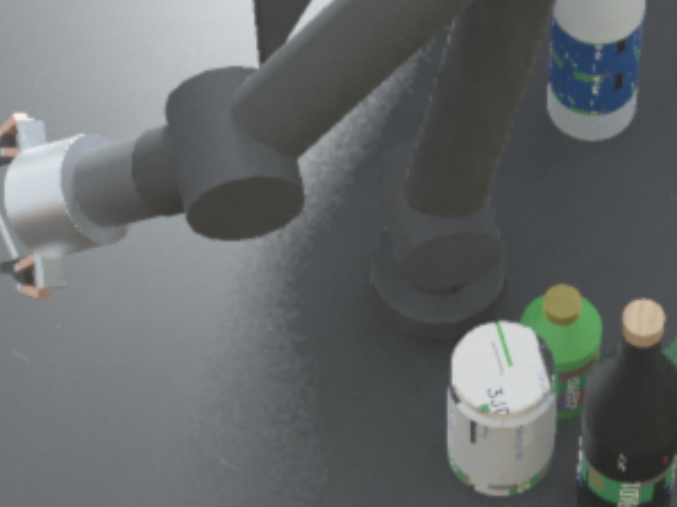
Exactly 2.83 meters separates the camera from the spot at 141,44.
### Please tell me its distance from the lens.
2.83 meters.

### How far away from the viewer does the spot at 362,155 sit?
About 2.77 meters.

